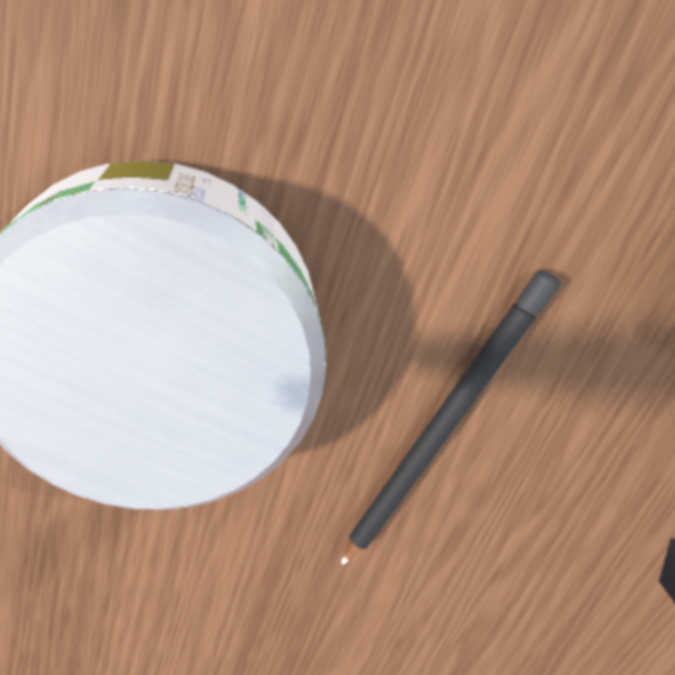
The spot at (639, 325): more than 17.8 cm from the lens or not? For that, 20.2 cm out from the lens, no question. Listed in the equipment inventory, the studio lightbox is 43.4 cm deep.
yes
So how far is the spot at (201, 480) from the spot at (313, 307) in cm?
roughly 5.4 cm
